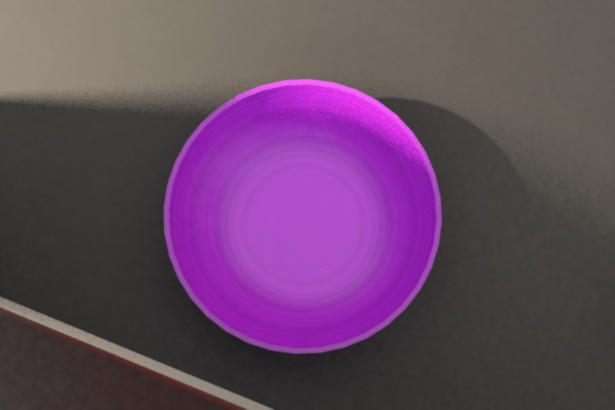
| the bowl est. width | 0.161 m |
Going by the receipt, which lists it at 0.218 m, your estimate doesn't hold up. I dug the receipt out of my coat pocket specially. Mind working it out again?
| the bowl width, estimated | 0.218 m |
